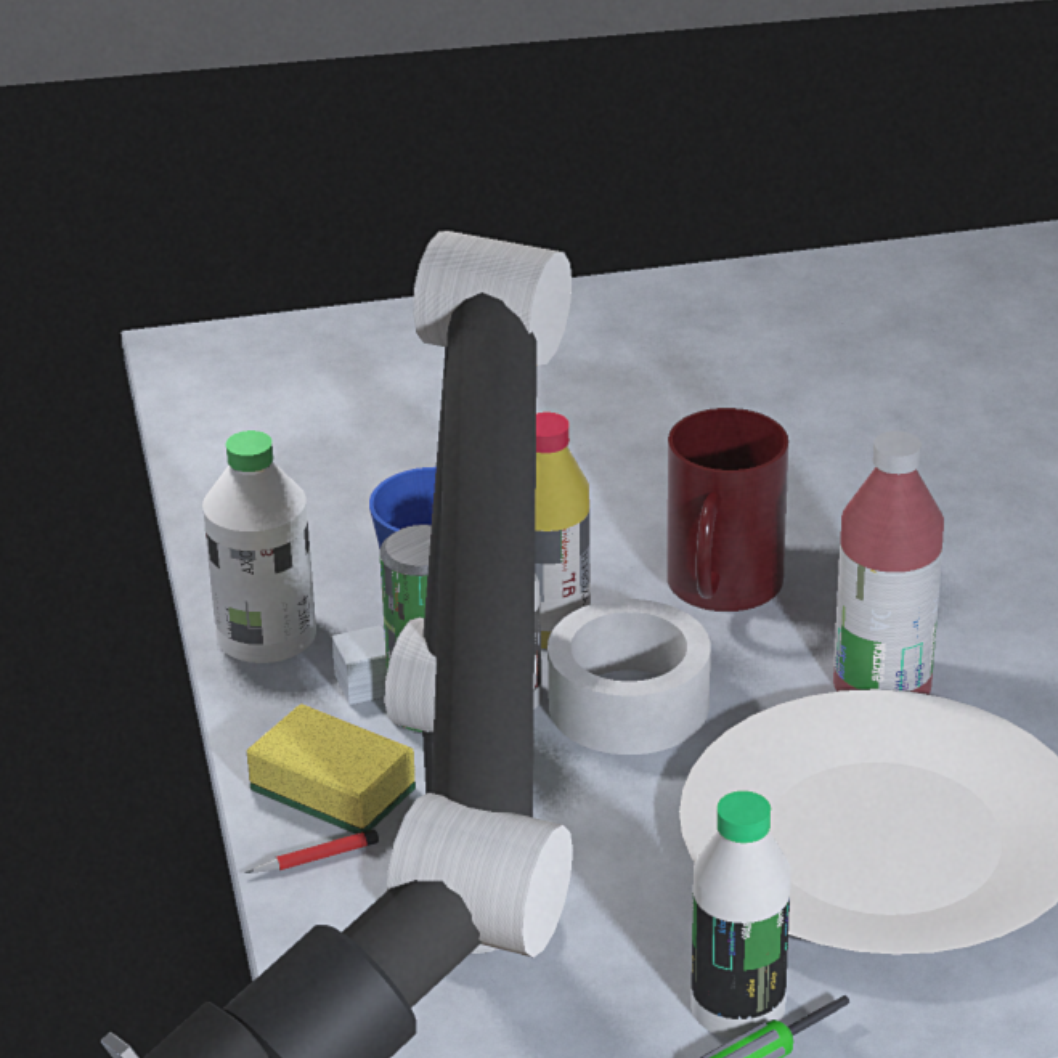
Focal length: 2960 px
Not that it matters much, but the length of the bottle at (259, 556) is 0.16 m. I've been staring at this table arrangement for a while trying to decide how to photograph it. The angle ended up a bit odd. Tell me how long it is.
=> 0.16 m.
